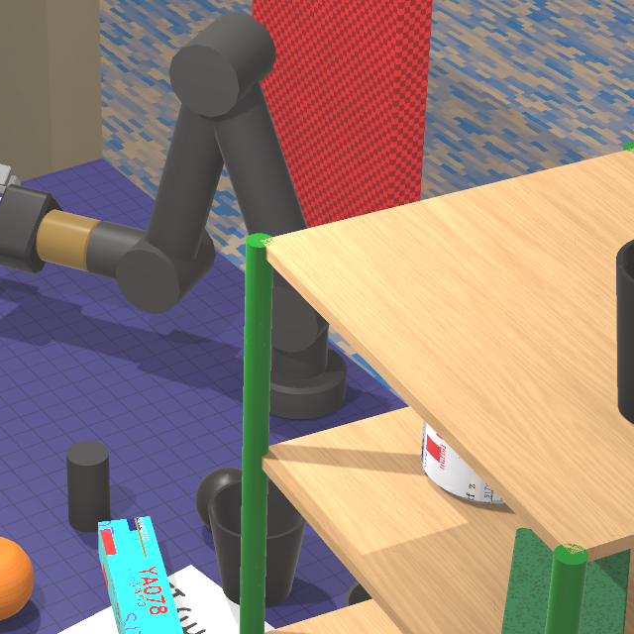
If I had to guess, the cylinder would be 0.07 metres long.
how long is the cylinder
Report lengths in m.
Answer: 0.08
